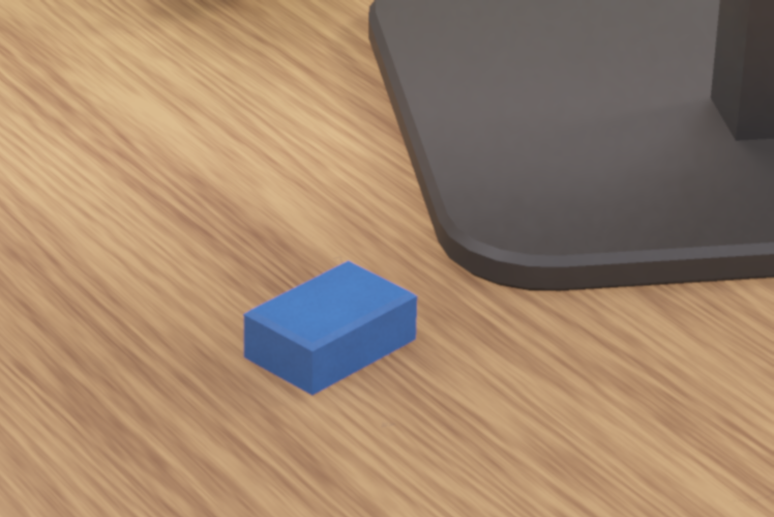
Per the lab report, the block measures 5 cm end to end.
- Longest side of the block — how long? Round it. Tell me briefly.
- No need to estimate: it's 5 cm.
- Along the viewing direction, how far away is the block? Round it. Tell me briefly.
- 74 cm.
